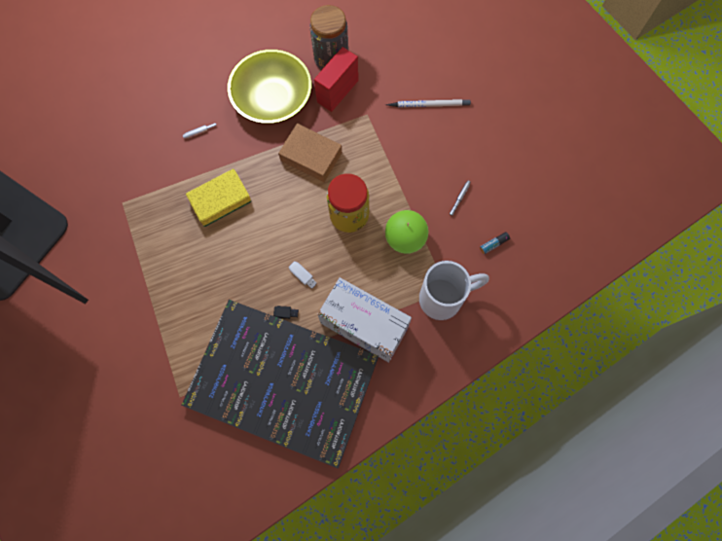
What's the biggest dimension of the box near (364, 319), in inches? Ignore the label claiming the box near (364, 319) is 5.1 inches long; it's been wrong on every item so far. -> 4.8
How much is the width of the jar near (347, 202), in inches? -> 2.4
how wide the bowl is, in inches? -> 5.6
